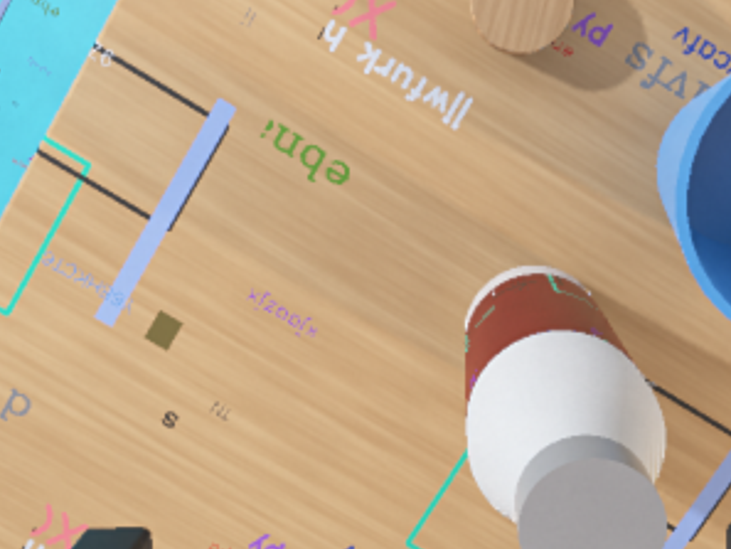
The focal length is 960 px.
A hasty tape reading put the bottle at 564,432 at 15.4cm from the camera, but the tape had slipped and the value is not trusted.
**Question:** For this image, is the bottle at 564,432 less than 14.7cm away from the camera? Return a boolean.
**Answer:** False

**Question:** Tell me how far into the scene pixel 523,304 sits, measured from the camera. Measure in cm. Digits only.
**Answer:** 28.2

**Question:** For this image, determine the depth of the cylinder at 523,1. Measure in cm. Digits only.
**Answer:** 29.9

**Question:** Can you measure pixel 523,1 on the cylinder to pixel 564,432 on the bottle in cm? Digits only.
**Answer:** 15.3

